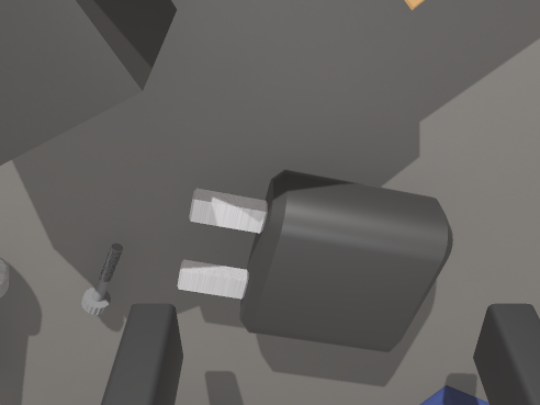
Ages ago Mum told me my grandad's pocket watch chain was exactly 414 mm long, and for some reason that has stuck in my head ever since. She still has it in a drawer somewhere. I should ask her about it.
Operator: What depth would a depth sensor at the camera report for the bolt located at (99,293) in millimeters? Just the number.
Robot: 145
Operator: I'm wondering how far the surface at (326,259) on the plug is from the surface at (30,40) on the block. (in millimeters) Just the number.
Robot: 71
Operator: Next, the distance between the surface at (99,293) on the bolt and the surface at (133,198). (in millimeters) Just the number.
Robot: 31
